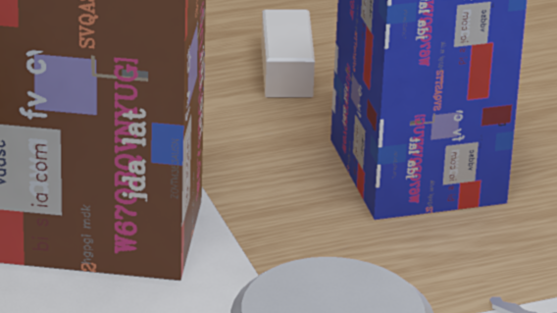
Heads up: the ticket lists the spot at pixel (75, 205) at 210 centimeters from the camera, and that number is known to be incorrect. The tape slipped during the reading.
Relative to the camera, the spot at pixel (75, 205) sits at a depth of 106 centimeters.
